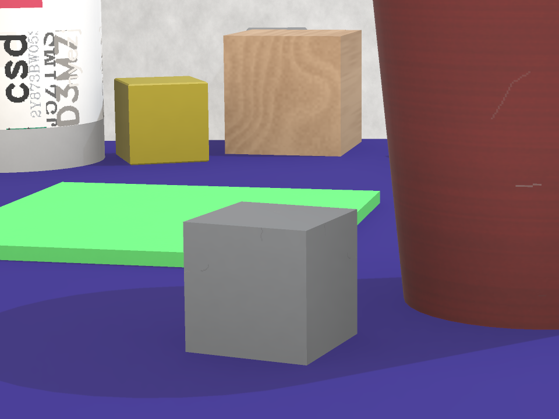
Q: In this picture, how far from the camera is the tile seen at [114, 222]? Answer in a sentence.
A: The camera is separated from the tile seen at [114, 222] by 40.9 centimetres.
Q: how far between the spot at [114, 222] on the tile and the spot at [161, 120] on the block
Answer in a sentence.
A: The Euclidean distance from the spot at [114, 222] on the tile to the spot at [161, 120] on the block measures 13.9 centimetres.
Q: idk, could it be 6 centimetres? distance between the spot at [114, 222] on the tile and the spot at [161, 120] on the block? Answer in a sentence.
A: Going straight from the spot at [114, 222] on the tile to the spot at [161, 120] on the block covers 13.9 centimetres.
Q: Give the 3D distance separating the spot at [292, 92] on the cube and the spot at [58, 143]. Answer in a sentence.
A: In the real scene, the spot at [292, 92] on the cube and the spot at [58, 143] are separated by 8.9 centimetres, point to point.
